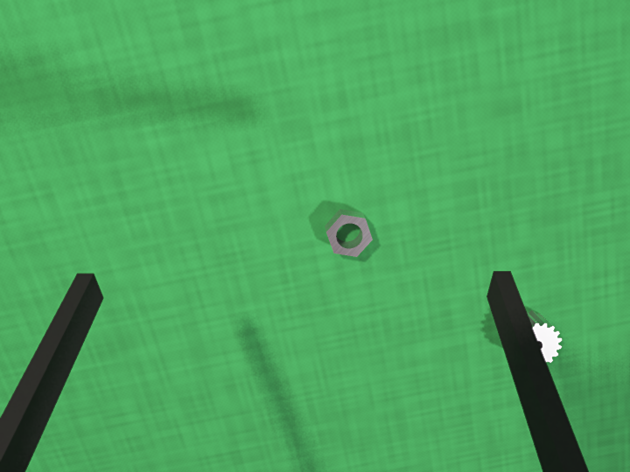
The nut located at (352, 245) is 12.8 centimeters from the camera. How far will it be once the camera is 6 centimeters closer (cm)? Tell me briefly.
It works out to 6.8 centimeters.

